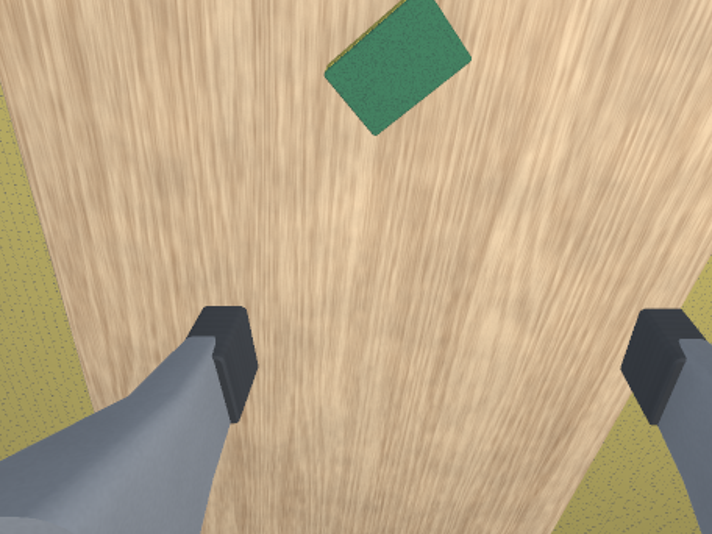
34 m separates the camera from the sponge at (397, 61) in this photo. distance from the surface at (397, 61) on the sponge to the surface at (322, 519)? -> 0.651 m
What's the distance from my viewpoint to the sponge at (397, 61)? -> Roughly 0.335 m. The 34 m figure must have the wrong number or unit.
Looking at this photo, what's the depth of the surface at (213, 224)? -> 0.449 m
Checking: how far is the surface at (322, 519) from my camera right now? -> 0.722 m
